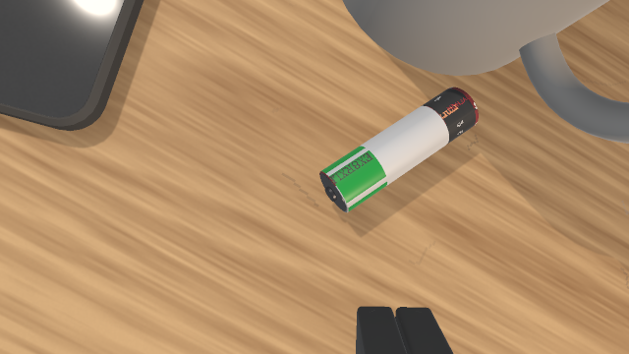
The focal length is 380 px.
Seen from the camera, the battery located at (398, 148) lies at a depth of 10.7 cm.
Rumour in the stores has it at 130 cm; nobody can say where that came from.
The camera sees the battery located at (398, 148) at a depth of 10.7 cm.
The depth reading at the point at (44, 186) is 10.5 cm.
